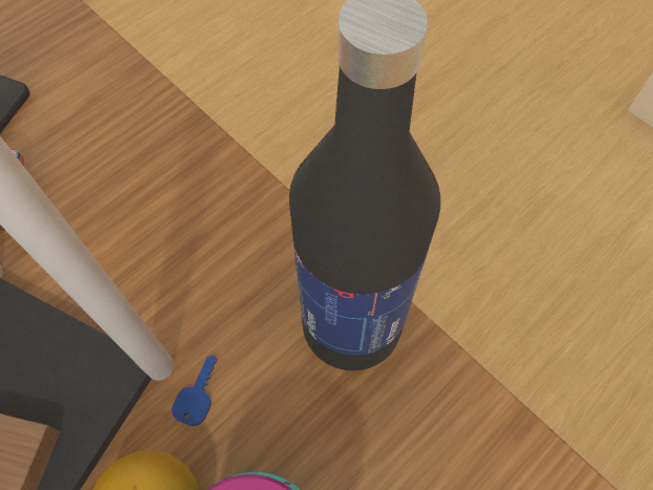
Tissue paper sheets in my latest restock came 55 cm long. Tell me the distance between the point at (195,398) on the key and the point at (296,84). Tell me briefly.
Approximately 123.7 cm.
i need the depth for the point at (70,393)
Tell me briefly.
Close to 44.5 cm.
